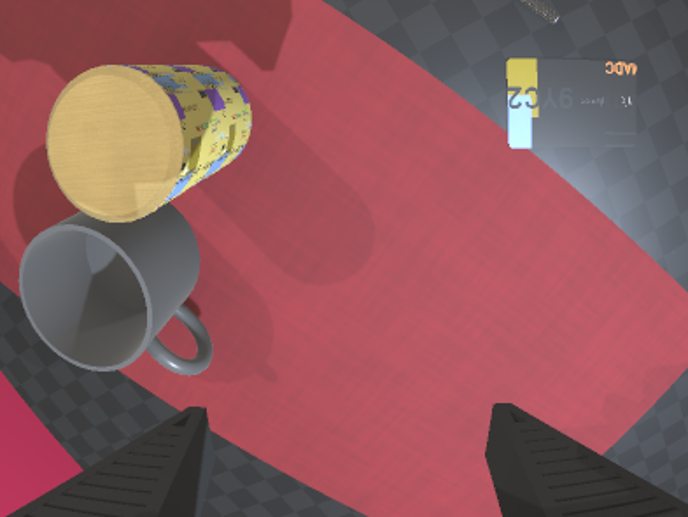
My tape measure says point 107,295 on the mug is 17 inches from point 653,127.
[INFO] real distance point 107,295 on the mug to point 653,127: 17 inches
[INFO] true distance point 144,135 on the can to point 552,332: 12 inches
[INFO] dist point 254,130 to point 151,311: 5 inches
